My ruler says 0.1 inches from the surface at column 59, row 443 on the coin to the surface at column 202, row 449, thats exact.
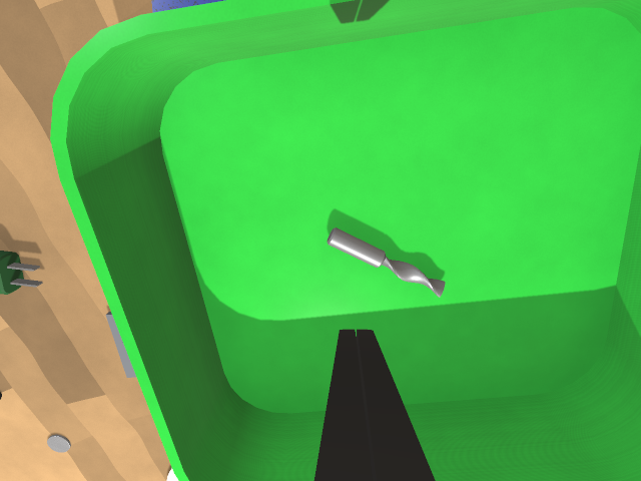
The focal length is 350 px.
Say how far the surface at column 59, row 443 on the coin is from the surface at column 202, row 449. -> 0.1 inches can't be right. It looks like about 7.5 inches.
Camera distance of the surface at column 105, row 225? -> It's about 6.5 inches away.
